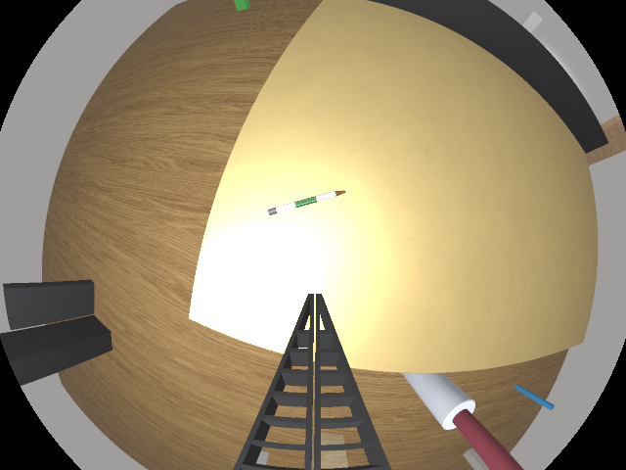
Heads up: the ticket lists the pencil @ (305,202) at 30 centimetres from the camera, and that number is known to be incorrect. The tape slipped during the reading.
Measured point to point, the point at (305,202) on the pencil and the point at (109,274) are 205.9 centimetres apart.
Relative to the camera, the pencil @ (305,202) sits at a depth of 28.7 centimetres.
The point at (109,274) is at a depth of 116.3 centimetres.
